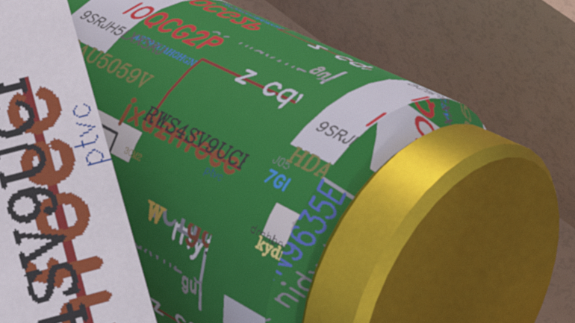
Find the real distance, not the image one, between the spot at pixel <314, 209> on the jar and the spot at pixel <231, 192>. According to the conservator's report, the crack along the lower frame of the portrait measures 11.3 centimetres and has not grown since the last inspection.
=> 1.8 centimetres
